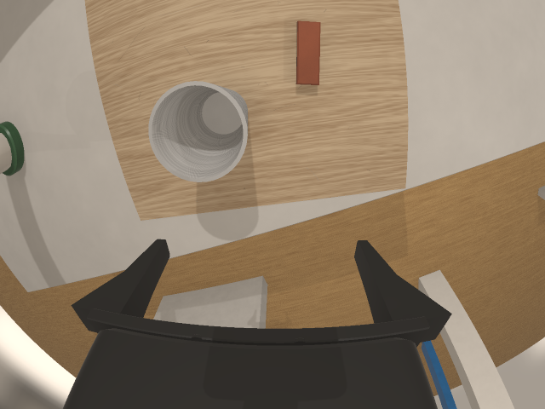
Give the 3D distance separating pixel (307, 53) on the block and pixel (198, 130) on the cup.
approximately 13 cm
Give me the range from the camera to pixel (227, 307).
approximately 136 cm
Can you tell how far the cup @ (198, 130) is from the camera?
approximately 25 cm
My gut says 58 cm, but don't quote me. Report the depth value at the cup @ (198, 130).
approximately 25 cm
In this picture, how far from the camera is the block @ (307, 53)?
approximately 23 cm
